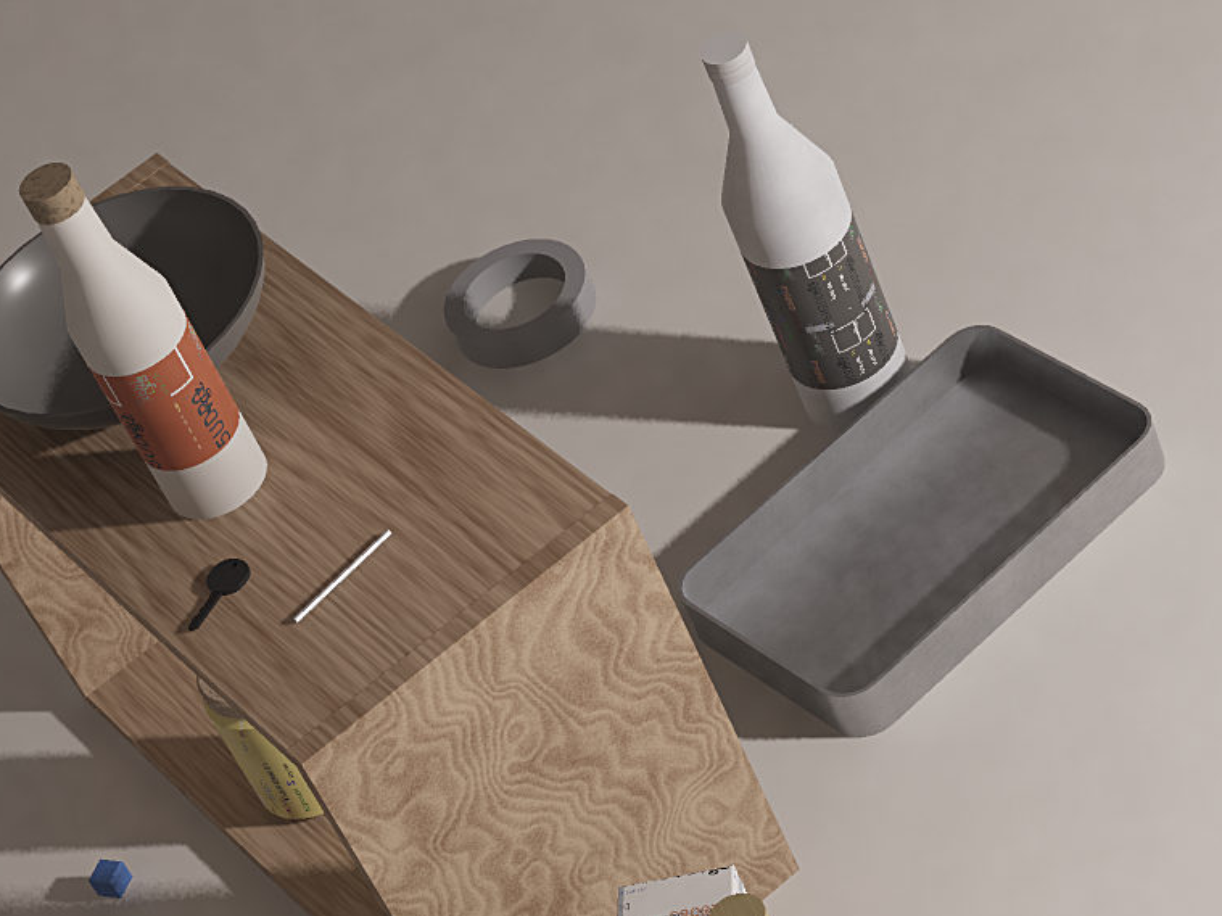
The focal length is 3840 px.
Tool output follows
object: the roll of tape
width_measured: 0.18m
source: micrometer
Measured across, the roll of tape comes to 0.18m.
